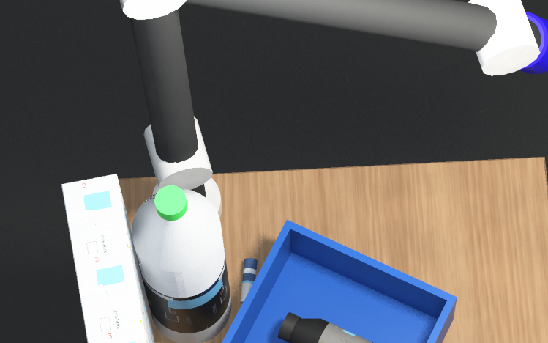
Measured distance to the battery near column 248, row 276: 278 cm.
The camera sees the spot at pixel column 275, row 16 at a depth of 226 cm.
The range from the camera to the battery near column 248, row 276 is 278 cm.
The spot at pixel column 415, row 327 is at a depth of 276 cm.
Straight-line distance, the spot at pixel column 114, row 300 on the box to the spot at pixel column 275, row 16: 39 cm.
